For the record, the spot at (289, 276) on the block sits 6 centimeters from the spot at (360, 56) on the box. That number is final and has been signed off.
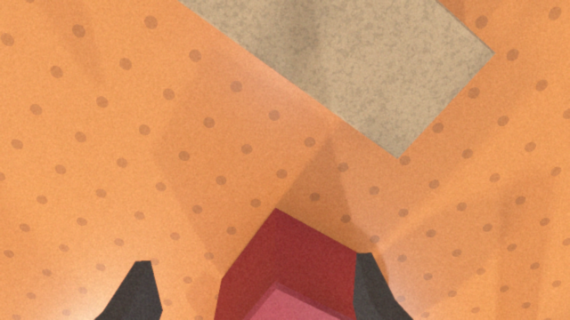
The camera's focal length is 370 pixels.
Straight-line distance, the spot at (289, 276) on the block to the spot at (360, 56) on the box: 6 centimeters.
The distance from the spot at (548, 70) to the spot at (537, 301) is 10 centimeters.
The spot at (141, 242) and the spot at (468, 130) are 12 centimeters apart.
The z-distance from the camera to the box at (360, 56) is 9 centimeters.
